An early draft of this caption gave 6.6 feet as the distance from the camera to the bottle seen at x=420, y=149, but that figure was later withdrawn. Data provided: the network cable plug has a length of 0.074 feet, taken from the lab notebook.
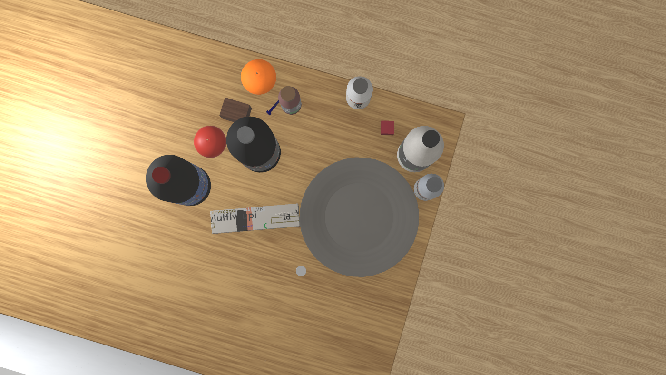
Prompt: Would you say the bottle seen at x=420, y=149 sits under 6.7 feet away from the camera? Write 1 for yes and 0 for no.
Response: 1

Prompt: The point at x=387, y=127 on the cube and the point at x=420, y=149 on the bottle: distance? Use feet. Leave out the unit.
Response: 0.7

